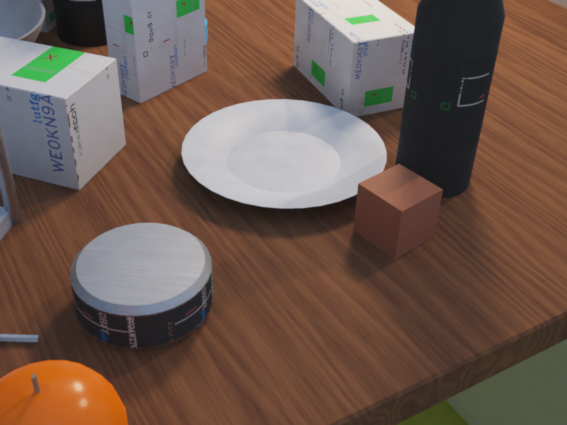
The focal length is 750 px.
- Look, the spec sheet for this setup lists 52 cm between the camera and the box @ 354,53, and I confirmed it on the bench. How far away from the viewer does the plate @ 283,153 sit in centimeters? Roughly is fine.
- 50 cm
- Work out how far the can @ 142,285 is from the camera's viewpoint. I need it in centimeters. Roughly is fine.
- 36 cm
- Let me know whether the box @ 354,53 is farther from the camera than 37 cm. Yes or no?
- yes
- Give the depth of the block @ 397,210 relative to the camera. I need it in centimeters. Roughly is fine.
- 41 cm
